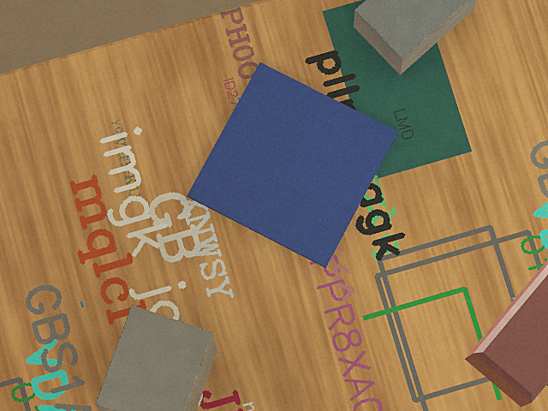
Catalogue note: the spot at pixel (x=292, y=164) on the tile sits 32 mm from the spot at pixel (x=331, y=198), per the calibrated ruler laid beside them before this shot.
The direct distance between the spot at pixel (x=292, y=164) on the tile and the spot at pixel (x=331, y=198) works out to 32 mm.
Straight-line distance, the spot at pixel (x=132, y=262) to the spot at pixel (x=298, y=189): 111 mm.
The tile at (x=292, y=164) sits 1346 mm from the camera.
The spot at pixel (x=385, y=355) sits 1324 mm from the camera.
